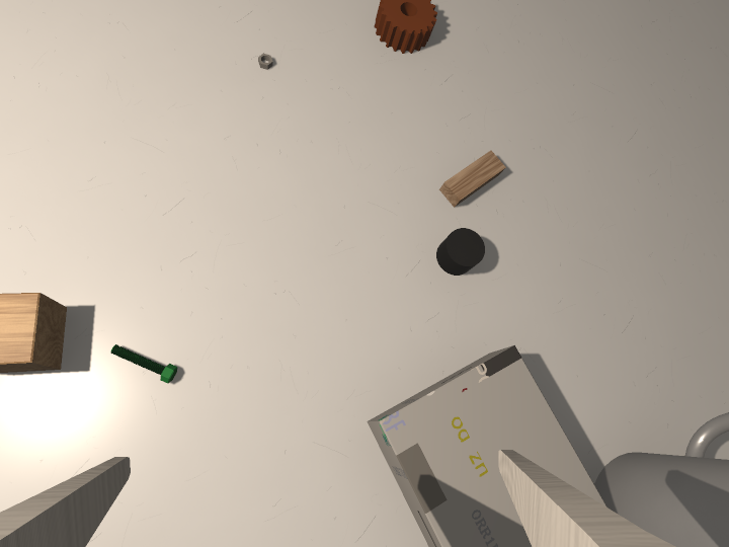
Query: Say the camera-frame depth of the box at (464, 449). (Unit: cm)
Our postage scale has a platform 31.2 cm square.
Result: about 27.3 cm
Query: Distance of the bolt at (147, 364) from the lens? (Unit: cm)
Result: about 28.6 cm
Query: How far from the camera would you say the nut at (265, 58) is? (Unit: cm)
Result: about 36.7 cm
